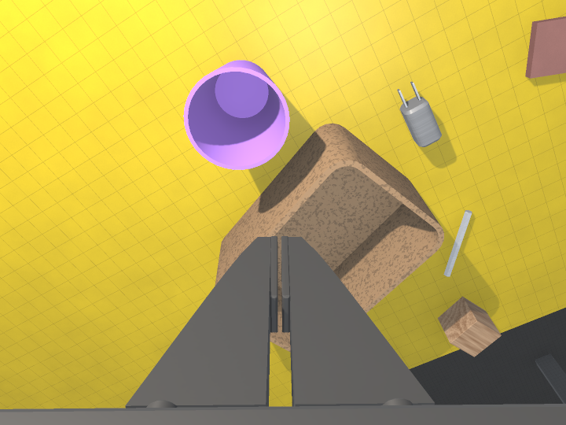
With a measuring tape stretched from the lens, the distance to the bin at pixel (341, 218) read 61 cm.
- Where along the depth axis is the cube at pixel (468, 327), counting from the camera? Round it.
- roughly 65 cm
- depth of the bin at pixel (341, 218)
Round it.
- 61 cm
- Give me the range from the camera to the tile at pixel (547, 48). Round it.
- roughly 50 cm
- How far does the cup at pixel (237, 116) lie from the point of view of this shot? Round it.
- roughly 53 cm
